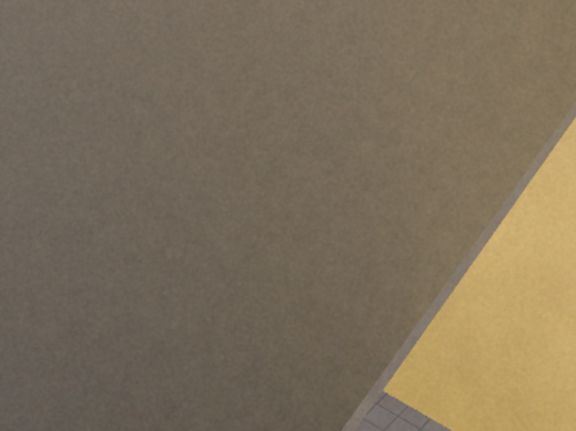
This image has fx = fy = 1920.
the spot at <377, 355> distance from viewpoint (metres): 0.5
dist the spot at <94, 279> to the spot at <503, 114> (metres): 0.24
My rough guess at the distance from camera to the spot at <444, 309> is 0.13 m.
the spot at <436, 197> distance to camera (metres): 0.5
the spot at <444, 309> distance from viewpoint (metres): 0.79
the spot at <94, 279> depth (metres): 0.31
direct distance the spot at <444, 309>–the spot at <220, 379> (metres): 0.4
